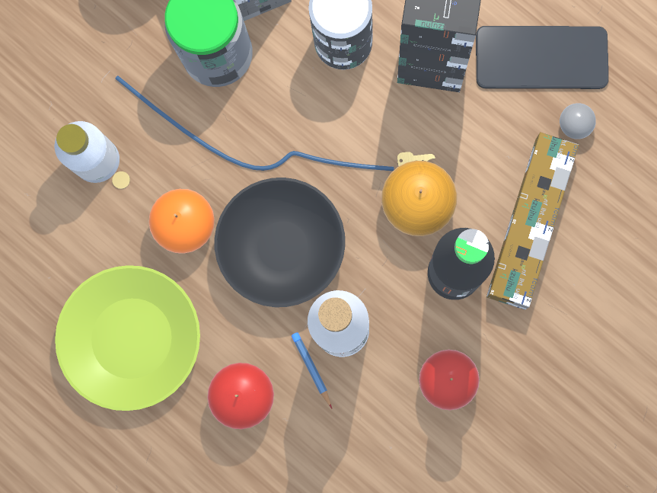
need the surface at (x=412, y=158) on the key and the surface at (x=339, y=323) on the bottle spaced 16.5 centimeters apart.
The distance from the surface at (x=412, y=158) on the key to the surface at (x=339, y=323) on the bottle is 31.1 centimeters.
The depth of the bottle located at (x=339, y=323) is 102.9 centimeters.
